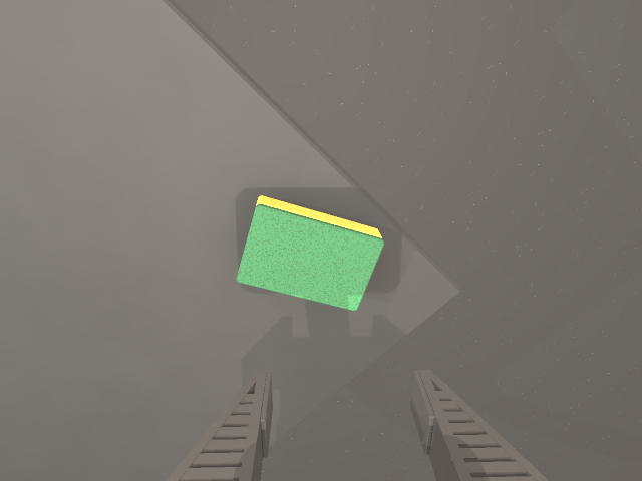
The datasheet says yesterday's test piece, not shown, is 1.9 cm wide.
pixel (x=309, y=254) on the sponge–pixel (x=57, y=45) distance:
20.1 cm.
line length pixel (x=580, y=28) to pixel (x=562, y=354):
88.4 cm.
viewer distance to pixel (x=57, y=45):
24.8 cm.
